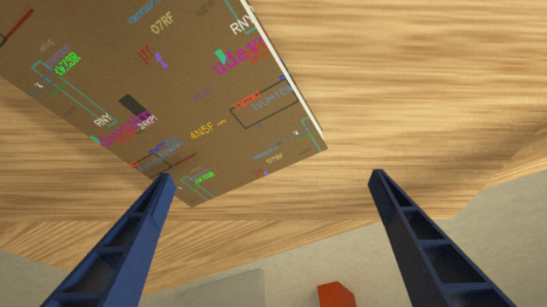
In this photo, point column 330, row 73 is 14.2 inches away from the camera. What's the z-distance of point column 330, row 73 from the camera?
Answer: 14.2 inches
